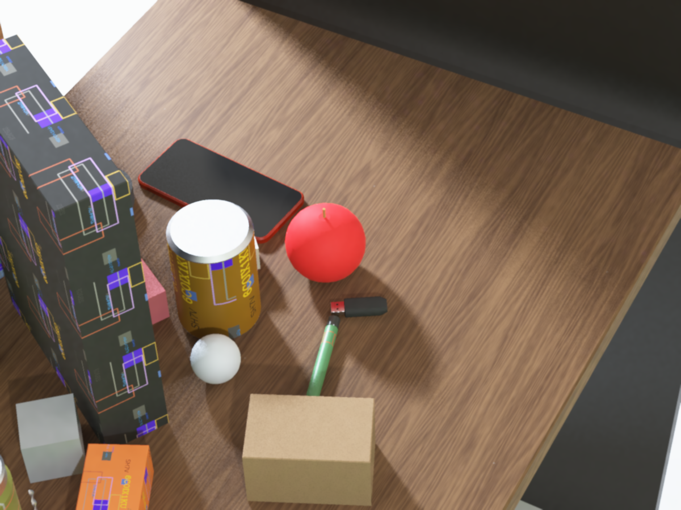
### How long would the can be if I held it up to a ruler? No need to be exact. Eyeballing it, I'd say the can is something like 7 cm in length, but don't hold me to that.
12 cm

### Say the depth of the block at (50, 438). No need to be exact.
132 cm

